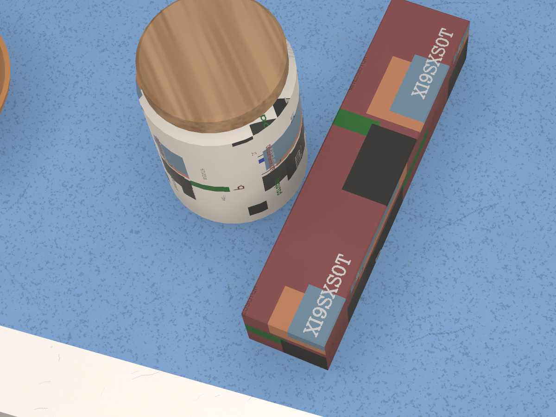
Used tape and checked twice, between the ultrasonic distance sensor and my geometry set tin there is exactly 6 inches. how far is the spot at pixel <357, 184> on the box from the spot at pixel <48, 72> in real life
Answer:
8.4 inches or so.
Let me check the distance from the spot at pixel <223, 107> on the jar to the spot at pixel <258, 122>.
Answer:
Approximately 0.9 inches.
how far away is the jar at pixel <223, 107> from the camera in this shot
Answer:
The jar at pixel <223, 107> sits about 23.1 inches away.
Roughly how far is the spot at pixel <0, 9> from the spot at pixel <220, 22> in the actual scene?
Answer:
Roughly 8.5 inches.
